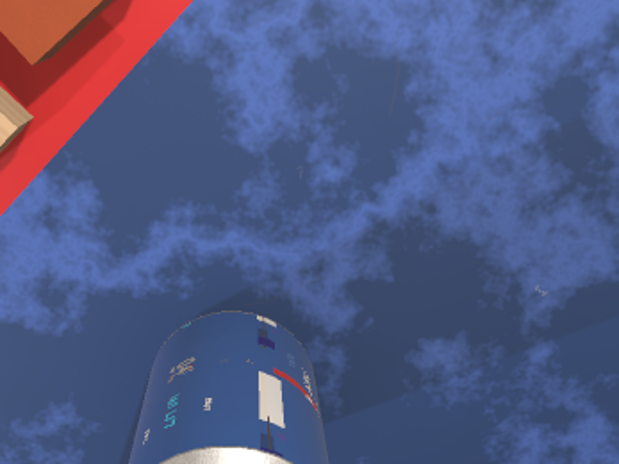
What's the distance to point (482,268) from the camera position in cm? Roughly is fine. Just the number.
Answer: 34
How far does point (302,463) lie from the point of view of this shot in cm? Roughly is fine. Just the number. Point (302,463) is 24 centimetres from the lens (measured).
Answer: 24
